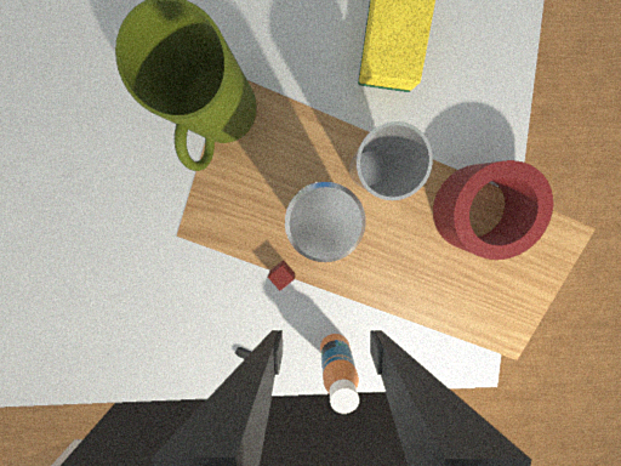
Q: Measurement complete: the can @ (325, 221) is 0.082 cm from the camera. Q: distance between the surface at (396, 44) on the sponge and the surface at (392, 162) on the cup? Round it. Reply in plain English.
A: Somewhere around 12 cm.
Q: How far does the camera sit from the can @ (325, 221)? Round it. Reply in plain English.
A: About 20 cm, going by the photo. Is 0.082 cm a typo?
